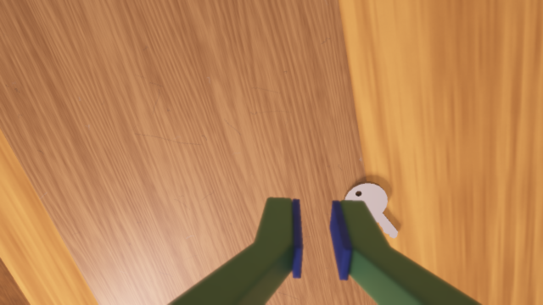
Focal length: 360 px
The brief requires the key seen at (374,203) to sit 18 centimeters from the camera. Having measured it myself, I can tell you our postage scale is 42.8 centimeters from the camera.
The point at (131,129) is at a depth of 21.5 centimeters.
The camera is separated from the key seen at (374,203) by 22.8 centimeters.
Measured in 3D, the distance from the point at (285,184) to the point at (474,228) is 13.1 centimeters.
